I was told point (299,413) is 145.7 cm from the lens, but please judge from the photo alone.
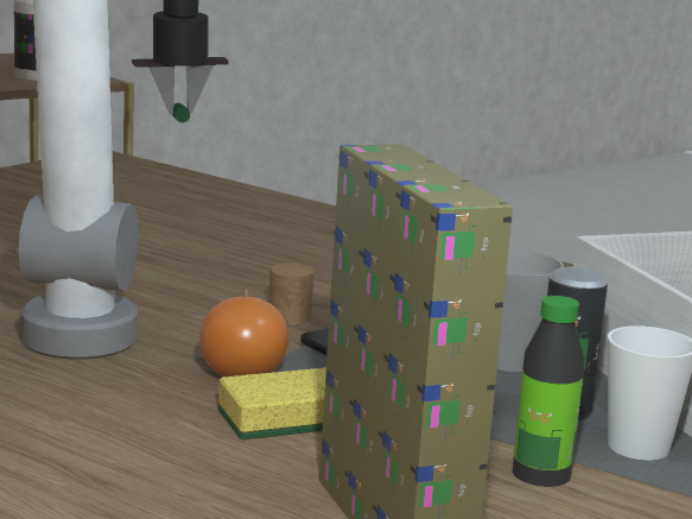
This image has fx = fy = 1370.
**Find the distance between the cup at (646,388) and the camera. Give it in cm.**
115.5 cm

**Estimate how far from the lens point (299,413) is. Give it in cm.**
119 cm

